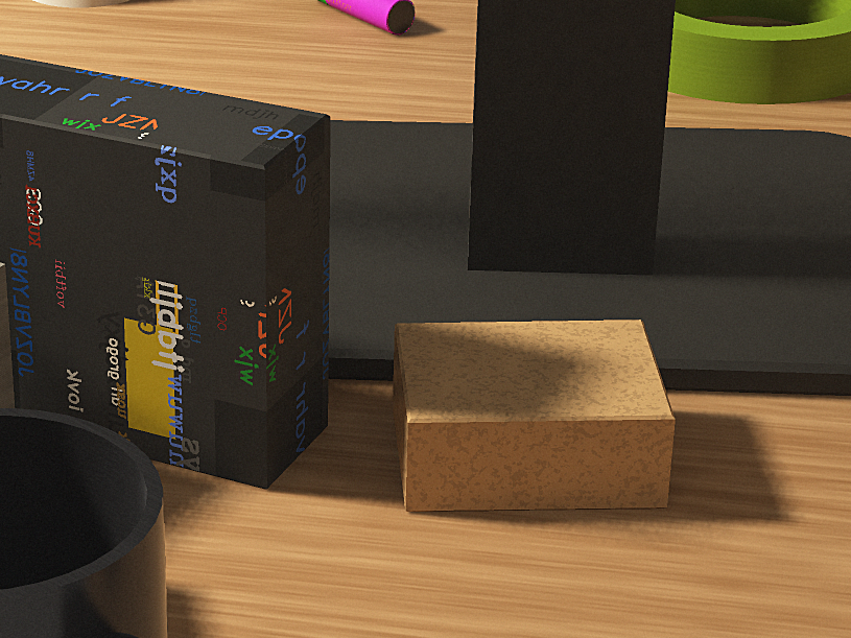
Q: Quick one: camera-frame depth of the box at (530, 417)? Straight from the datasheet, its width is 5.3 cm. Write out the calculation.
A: Physical size = 5.3 cm, as given
Opposite edges: (394, 417), (673, 413)
Size in the image = √((673 - 394)² + (417 - 413)²) = 279 px
Focal length ≈ 2420 px
Depth = focal length · physical size / size in the image = 2420 · 5.3 / 279 = 46.0 cm
